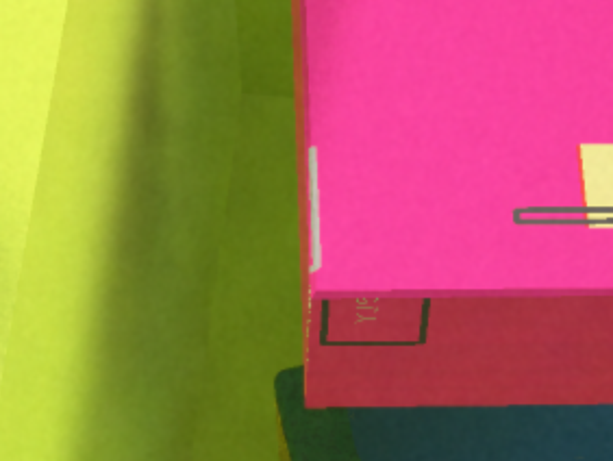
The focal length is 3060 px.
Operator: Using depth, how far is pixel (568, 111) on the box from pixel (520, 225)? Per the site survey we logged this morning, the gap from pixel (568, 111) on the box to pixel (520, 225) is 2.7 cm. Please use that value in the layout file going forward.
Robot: 2.7 cm
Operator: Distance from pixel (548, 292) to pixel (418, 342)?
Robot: approx. 2.6 cm
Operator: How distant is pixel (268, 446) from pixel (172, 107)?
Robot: approx. 13.3 cm
